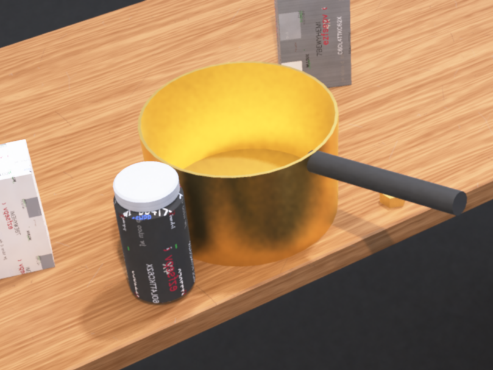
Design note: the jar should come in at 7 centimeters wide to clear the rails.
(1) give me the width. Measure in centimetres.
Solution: 6.3 centimetres
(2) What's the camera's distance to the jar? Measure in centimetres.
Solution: 103.8 centimetres
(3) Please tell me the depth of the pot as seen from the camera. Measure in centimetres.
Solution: 127 centimetres
